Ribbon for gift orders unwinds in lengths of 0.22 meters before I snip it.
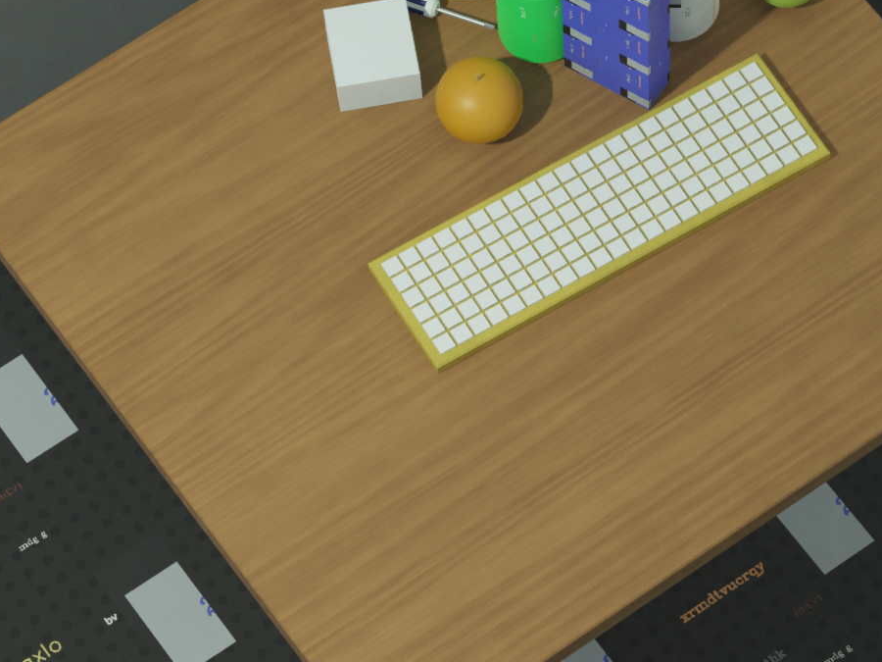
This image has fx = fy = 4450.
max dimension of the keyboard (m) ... 0.43
